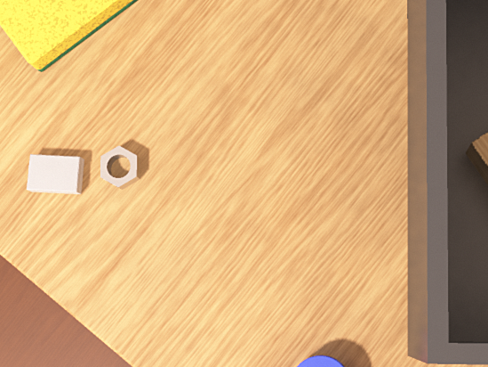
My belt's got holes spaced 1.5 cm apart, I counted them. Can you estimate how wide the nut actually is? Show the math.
Depth ≈ 76.3 cm
Edge pixels: (100, 156), (140, 178)
Apparent size = √((140 − 100)² + (178 − 156)²) = 46 px
Focal length ≈ 1090 px
Actual size = depth × apparent size / focal length = 76.3 × 46 / 1090 = 3.2 cm
